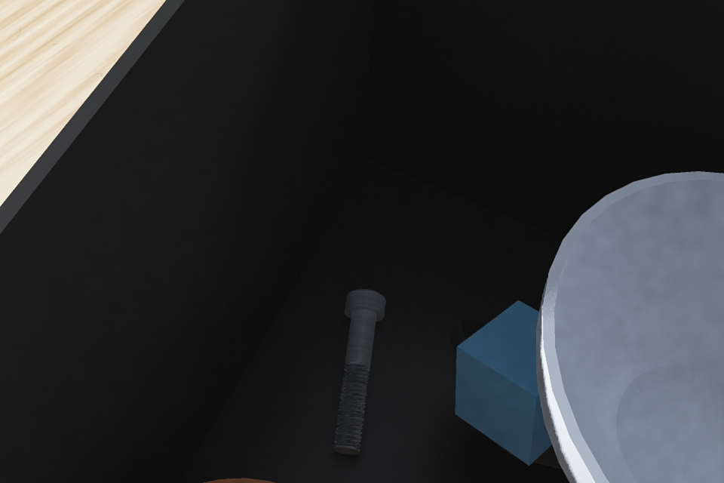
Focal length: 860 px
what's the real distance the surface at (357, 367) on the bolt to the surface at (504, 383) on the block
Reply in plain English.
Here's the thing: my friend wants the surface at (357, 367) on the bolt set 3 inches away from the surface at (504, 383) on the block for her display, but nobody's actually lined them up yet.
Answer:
Looks like 5.4 inches.
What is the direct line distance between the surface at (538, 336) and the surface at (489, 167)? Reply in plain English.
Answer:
Somewhere around 8 inches.
